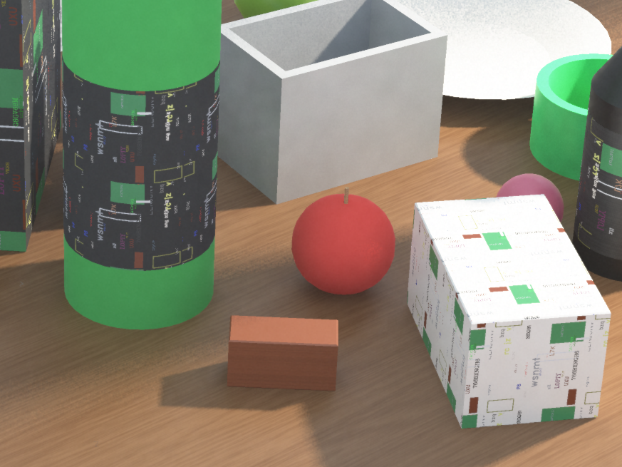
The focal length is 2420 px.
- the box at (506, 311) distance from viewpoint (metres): 1.3
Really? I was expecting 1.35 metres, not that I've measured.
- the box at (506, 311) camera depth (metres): 1.3
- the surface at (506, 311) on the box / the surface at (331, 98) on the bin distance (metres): 0.26
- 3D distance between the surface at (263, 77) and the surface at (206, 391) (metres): 0.24
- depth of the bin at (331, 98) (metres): 1.5
